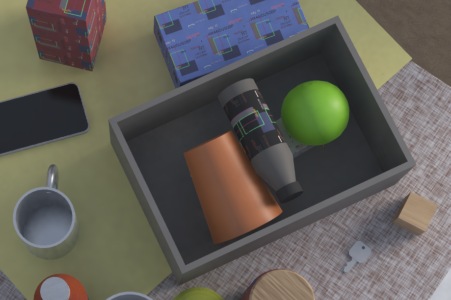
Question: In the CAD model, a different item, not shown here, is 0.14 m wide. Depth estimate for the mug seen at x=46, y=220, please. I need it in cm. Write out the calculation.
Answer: Physical size ≈ 7.4 cm
Edge pixels: (14, 227), (72, 204)
Size in the image = √((72 − 14)² + (227 − 204)²) = 62 px
Focal length ≈ 1210 px
Depth = focal length × physical size ÷ size in the image = 1210 × 7.4 ÷ 62 = 144.4 cm
